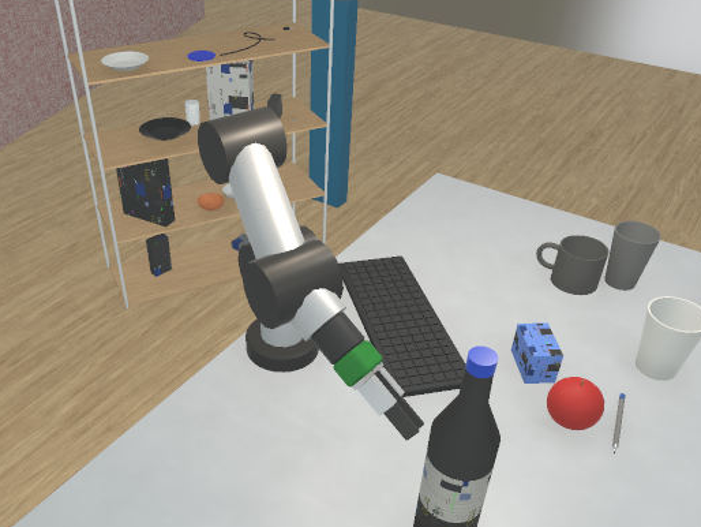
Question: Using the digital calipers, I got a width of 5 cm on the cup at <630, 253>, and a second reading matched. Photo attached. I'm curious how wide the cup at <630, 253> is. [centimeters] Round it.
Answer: 5 cm

